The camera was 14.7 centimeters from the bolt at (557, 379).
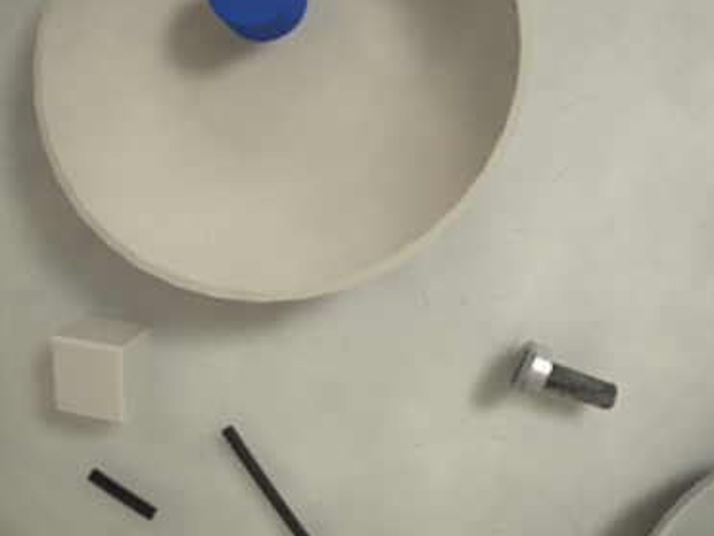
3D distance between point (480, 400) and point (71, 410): 12.3 centimeters
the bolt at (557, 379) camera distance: 14.7 centimeters
